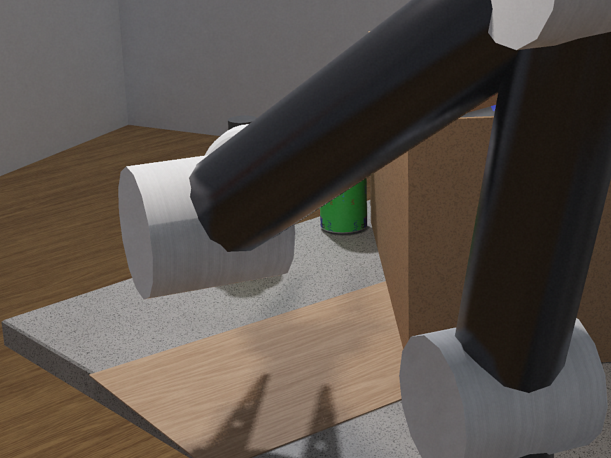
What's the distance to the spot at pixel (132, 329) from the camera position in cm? Roughly 114.9 centimeters.
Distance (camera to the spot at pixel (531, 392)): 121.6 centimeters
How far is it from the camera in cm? 121.6 centimeters.
